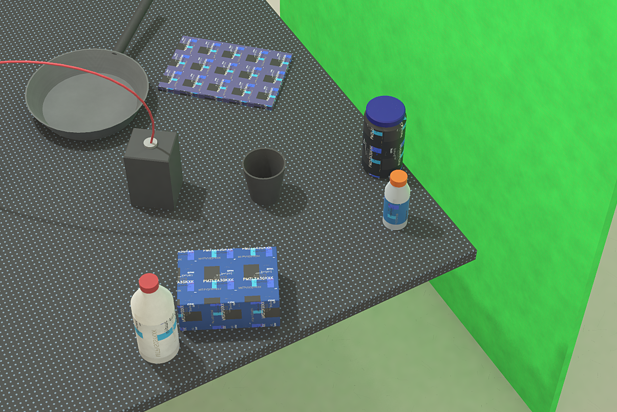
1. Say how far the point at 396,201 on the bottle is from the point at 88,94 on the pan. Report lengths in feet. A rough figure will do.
Approximately 2 feet
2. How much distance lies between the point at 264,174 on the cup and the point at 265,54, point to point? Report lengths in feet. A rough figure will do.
Approximately 1 foot
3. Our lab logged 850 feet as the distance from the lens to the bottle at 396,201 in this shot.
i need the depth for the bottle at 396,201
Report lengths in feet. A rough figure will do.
I think there's been a mix-up: it looks like 7 feet, not 850 feet.
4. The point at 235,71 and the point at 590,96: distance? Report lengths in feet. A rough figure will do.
Approximately 2 feet
